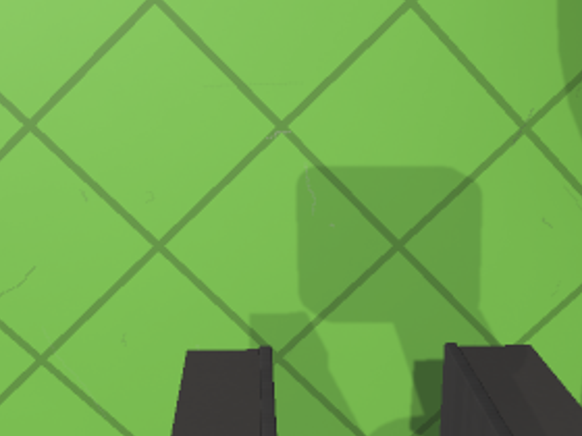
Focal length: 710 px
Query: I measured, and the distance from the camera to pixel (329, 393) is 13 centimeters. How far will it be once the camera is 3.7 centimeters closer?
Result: 9.3 centimeters
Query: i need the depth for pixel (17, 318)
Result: 12.1 centimeters
